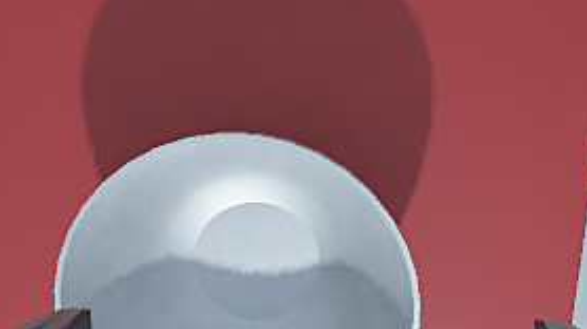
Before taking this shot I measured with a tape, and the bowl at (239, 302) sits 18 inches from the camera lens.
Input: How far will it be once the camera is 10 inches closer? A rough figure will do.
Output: It works out to 8 inches.
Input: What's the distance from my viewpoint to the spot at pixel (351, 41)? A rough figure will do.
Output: It's 17 inches away.
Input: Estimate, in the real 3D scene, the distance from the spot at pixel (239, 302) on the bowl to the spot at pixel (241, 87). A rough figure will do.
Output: I get 5 inches.
